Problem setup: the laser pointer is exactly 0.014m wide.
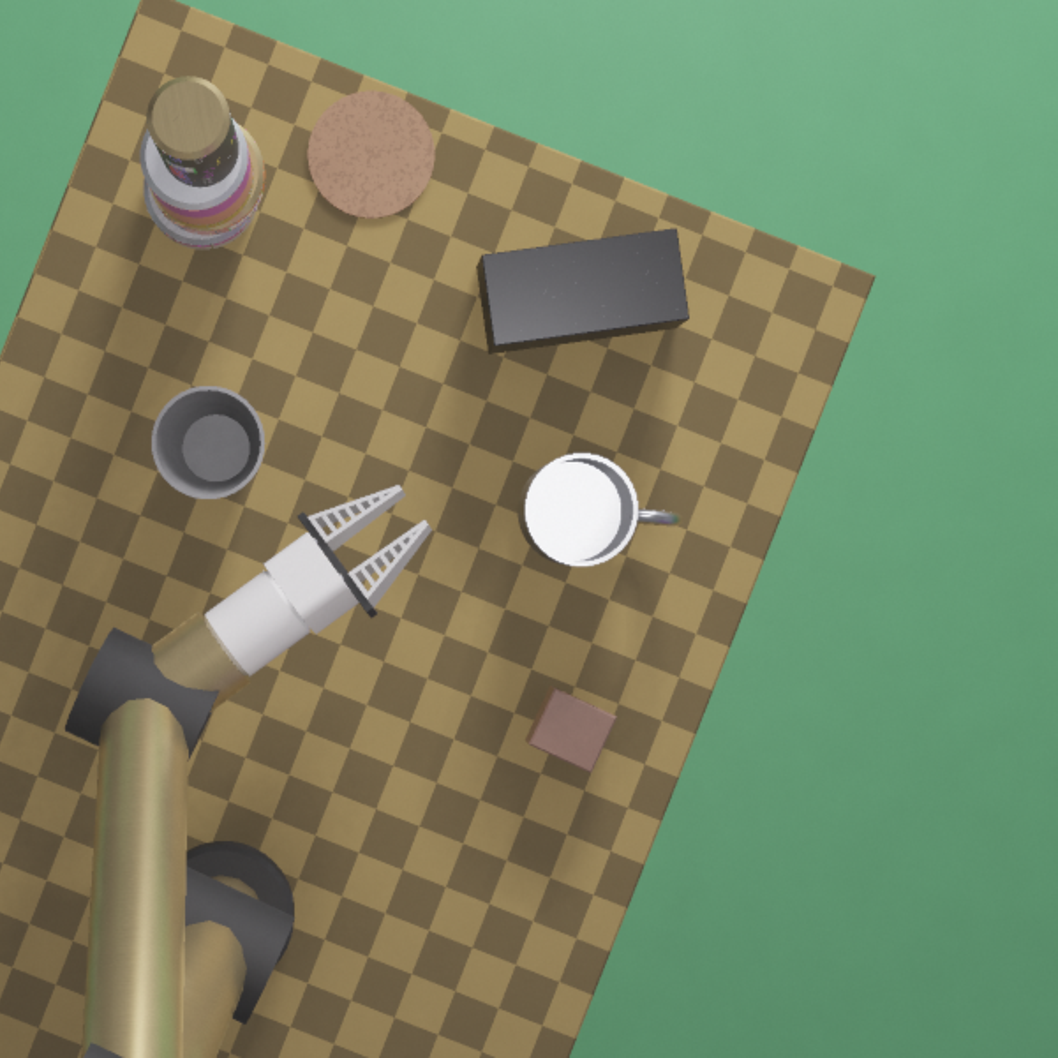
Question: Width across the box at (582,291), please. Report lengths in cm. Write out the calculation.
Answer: Distance: about 186.2 cm
Edge pixels: (575, 241), (589, 339)
Size in pixels = sqrt((589 - 575)^2 + (339 - 241)^2) = 99 px
Focal length: about 2590 px
True size = distance * size in pixels / focal length = 186.2 * 99 / 2590 = 7.1 cm
